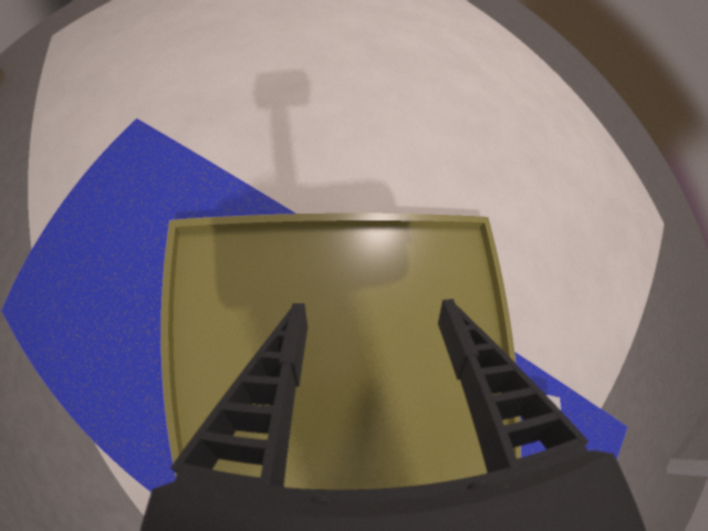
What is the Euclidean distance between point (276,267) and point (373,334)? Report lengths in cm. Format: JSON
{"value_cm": 7.9}
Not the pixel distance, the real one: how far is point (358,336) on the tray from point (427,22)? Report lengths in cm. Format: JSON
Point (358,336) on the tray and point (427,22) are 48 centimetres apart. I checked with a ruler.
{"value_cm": 48}
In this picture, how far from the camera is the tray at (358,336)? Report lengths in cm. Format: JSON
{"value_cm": 18.9}
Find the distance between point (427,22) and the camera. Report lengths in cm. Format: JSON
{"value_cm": 35.1}
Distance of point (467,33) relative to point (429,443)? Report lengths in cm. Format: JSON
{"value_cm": 56.9}
